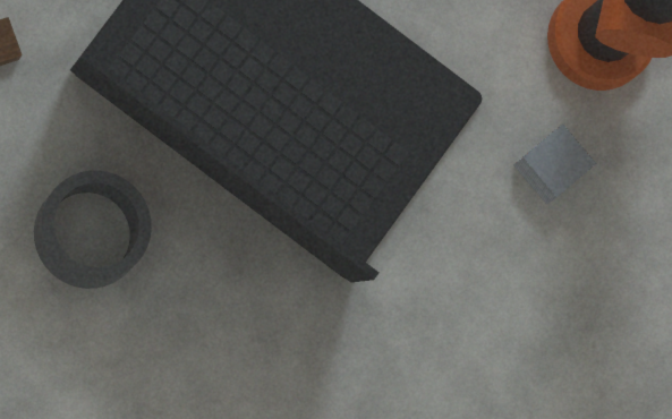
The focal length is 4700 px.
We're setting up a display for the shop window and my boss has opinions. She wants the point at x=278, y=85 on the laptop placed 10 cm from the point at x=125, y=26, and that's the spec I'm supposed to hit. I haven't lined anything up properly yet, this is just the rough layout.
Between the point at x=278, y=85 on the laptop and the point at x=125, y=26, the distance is 15 cm.
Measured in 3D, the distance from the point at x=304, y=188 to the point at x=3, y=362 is 32 cm.
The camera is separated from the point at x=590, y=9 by 426 cm.
